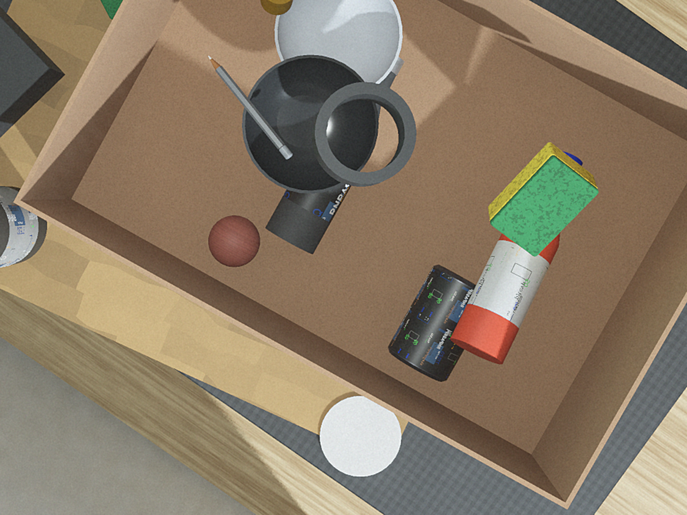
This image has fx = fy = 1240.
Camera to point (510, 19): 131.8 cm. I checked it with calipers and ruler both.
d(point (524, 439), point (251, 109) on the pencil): 51.4 cm
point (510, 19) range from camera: 131.8 cm
